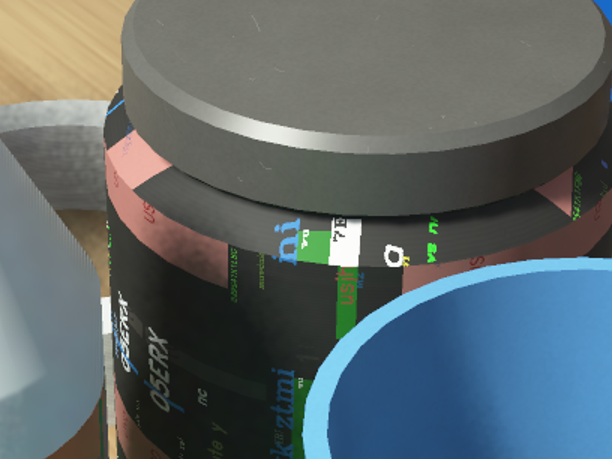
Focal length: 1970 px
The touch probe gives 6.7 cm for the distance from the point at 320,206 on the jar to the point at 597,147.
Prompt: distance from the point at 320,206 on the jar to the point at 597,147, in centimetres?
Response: 6.7

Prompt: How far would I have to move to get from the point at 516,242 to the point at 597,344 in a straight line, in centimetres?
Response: 4.3

